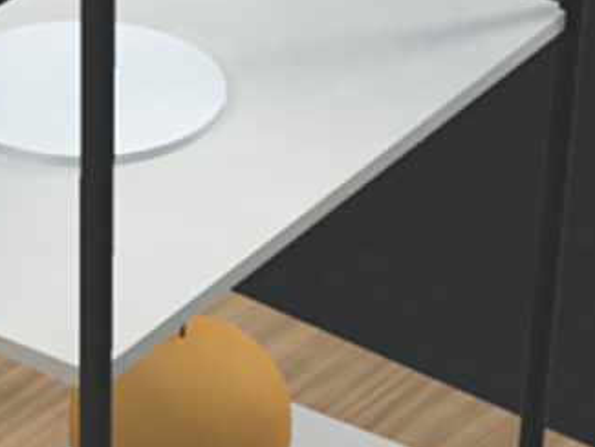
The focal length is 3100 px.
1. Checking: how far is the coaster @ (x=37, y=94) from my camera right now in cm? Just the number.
96.4
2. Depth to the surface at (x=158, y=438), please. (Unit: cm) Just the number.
106.7
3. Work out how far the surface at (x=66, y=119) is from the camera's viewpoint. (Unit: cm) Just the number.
95.1
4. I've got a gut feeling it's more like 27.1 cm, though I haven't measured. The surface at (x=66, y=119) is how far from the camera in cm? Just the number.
95.1
